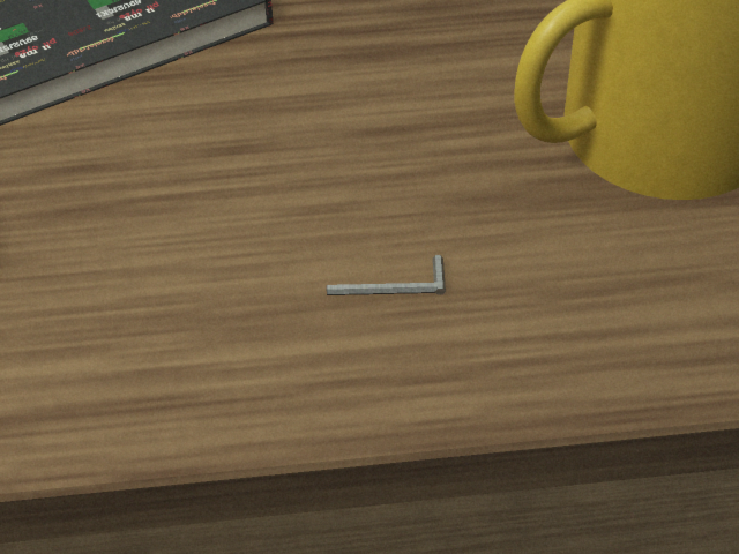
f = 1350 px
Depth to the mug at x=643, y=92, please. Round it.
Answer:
About 0.51 metres
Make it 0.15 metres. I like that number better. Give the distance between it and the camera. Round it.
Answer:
About 0.51 metres
